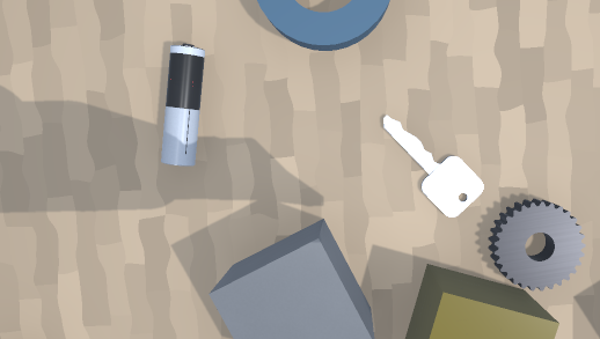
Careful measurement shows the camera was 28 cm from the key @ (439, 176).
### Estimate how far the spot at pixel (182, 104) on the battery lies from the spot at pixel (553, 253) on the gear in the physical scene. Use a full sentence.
In the real scene, the spot at pixel (553, 253) on the gear and the spot at pixel (182, 104) on the battery are separated by 18.6 cm, point to point.

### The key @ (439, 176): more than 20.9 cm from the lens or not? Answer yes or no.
yes

